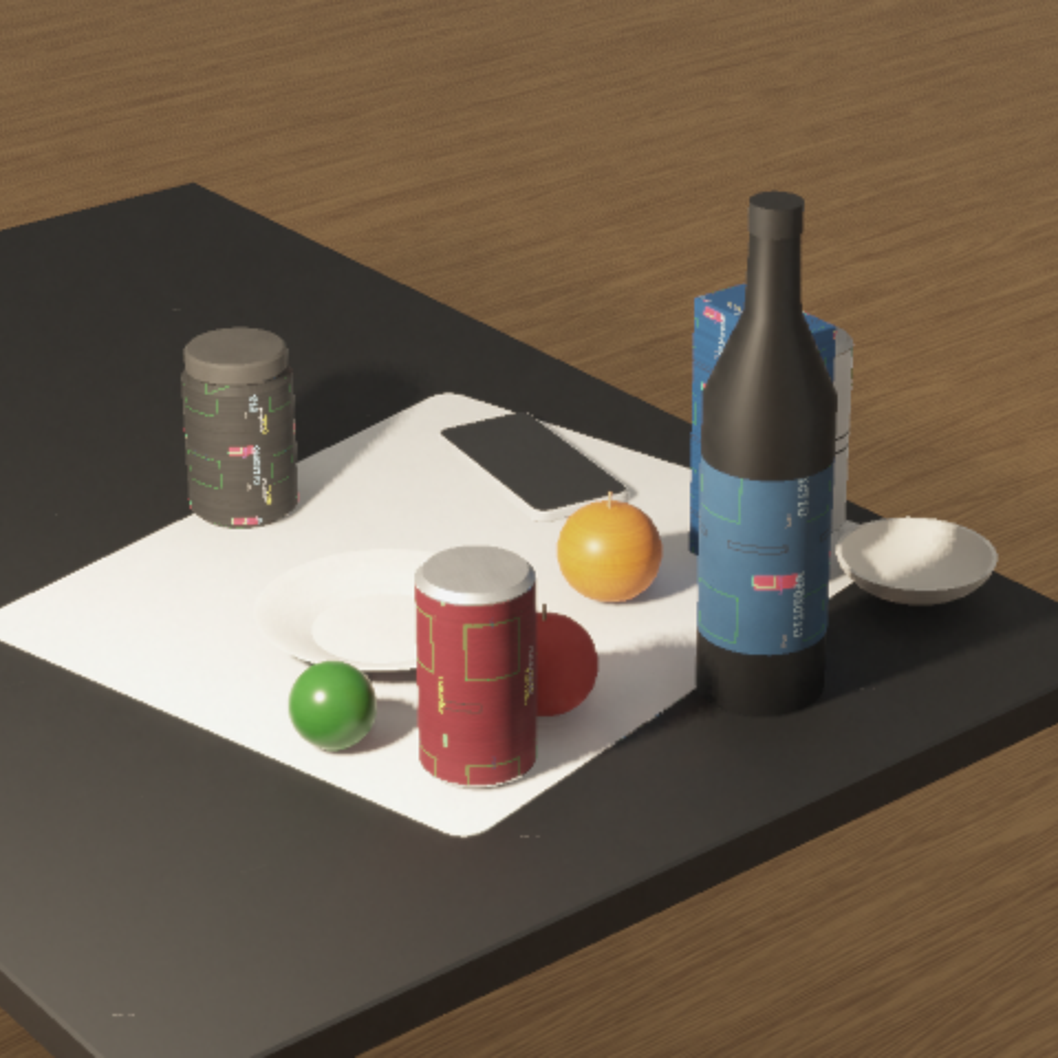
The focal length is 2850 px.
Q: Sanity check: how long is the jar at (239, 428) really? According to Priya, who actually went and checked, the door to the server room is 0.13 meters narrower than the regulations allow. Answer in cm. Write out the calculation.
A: Distance from the camera ≈ 184.6 cm
Edges: (233, 328), (246, 528)
Size in pixels = √((246 − 233)² + (528 − 328)²) = 200 px
True size = distance from the camera × size in pixels ÷ focal length = 184.6 × 200 ÷ 2850 = 13.0 cm
